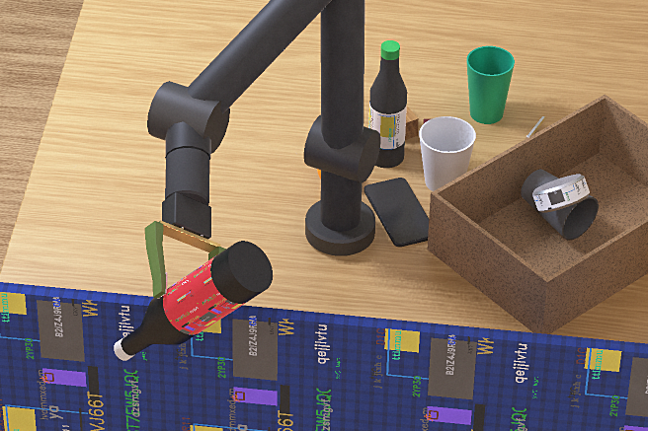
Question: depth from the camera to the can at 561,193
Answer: 4.08 metres

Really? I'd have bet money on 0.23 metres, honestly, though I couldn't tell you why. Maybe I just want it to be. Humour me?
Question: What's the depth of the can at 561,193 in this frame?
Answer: 4.08 metres

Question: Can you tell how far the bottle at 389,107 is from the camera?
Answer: 4.24 metres

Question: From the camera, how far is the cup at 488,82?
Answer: 4.34 metres

